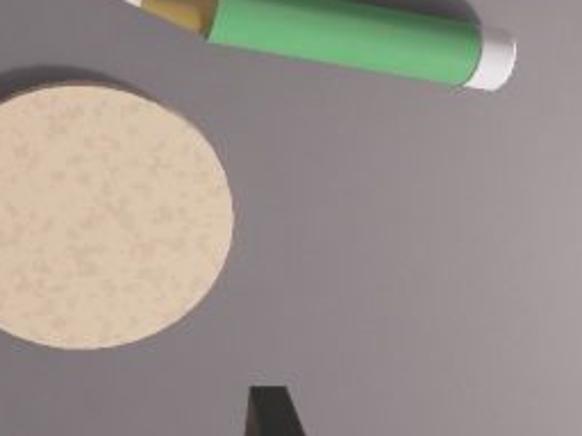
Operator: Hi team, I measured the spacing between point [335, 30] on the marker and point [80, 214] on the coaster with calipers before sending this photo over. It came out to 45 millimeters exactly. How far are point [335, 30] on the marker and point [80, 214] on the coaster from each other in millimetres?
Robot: 45 millimeters
